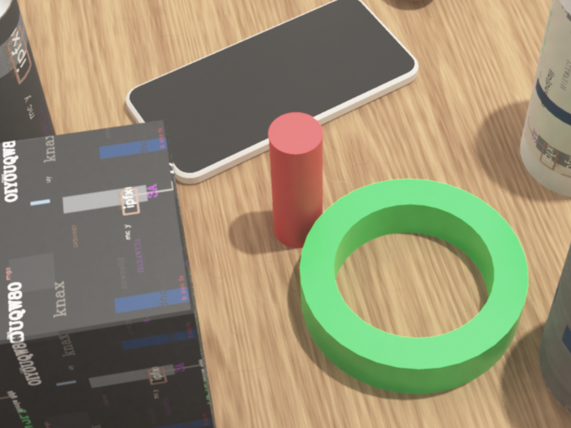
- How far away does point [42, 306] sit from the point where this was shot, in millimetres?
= 319
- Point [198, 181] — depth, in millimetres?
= 602
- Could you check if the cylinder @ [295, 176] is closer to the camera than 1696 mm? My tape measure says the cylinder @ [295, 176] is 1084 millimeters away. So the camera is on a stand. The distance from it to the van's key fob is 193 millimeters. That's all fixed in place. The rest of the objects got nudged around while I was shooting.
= yes
